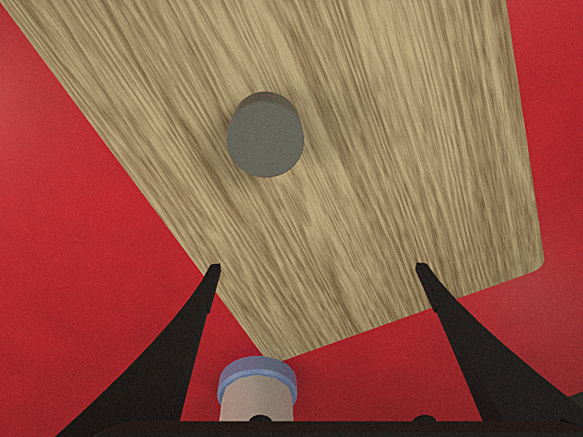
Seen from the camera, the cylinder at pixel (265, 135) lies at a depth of 9.8 inches.
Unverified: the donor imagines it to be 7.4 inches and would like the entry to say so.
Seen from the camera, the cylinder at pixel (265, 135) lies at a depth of 9.8 inches.
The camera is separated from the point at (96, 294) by 14.1 inches.
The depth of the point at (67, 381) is 16.3 inches.
